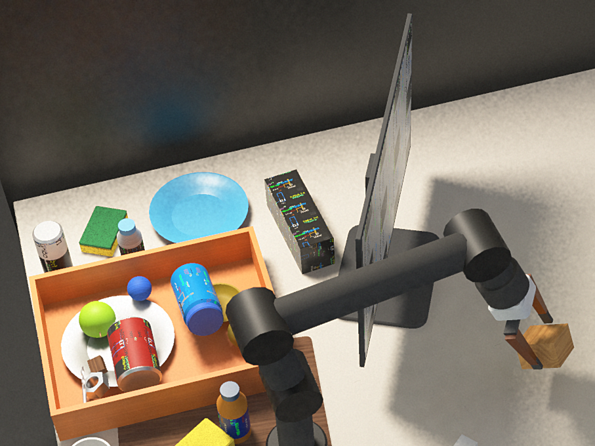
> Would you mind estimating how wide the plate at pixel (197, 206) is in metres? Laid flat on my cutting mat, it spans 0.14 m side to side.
0.14 m
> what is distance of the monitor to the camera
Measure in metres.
1.64 m
